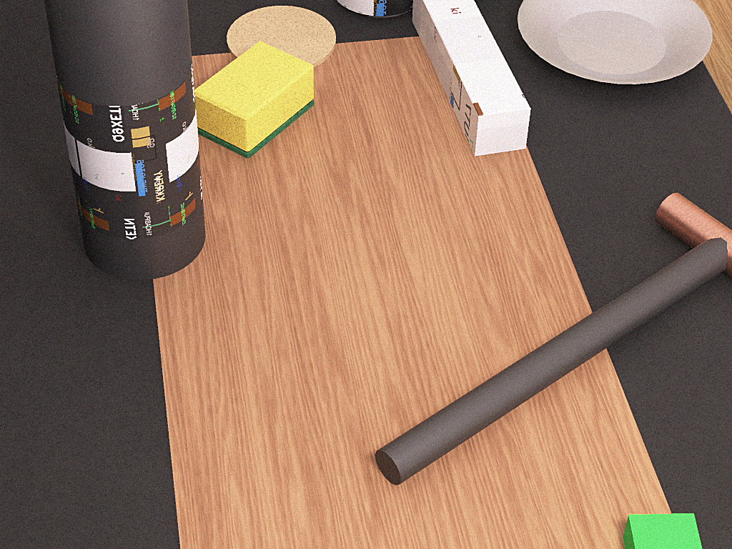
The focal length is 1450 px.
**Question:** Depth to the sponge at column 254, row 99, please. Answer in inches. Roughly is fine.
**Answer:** 43 in from the camera.

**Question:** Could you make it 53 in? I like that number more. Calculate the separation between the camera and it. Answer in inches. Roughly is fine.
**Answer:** It's roughly 43 in from the lens.

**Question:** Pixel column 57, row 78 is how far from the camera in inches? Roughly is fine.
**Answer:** The camera is 37 in from pixel column 57, row 78.

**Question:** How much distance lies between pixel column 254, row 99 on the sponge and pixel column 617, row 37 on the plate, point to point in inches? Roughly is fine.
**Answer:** Roughly 13 in in a straight line.

